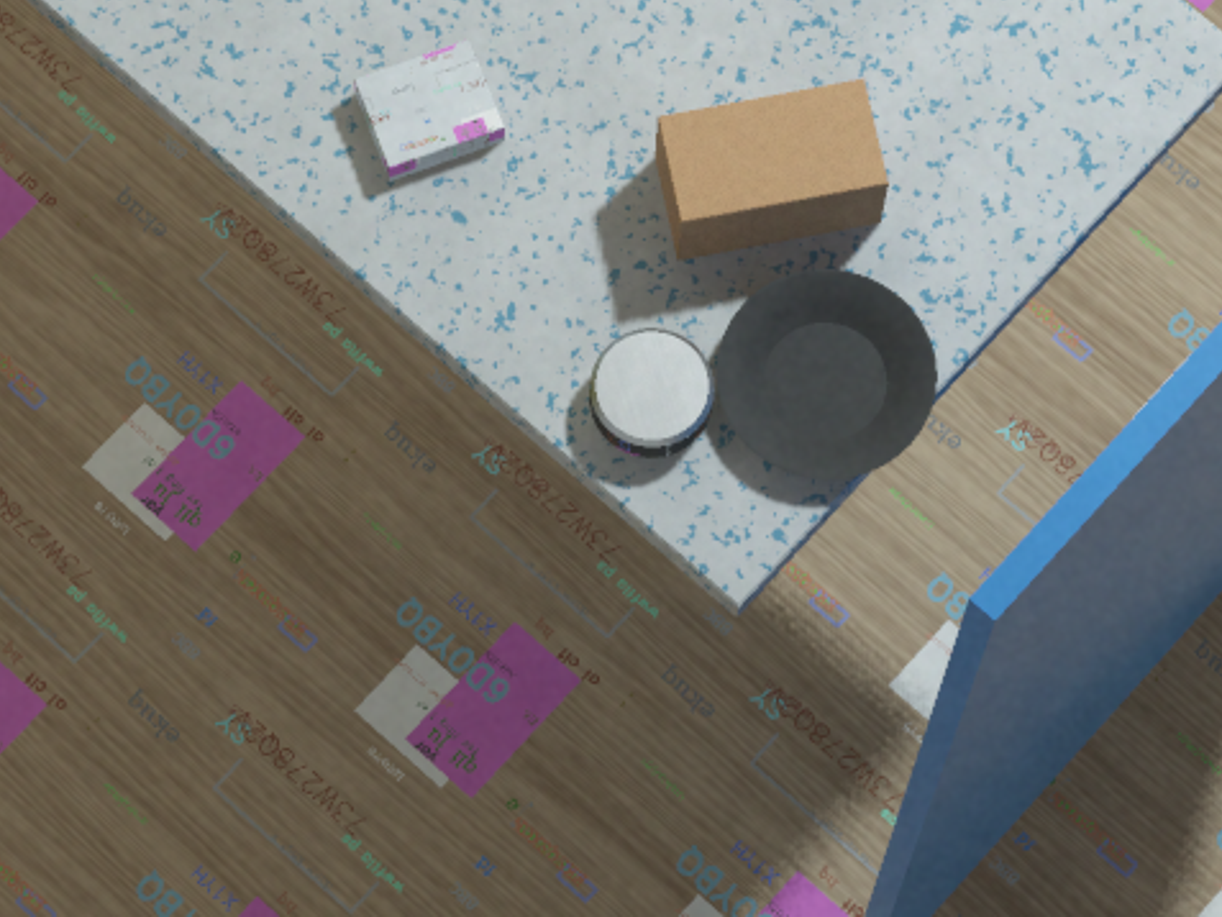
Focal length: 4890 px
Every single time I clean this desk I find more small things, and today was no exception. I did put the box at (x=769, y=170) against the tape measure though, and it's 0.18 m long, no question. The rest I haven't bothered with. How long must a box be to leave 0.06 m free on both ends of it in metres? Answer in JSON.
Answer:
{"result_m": 0.3}
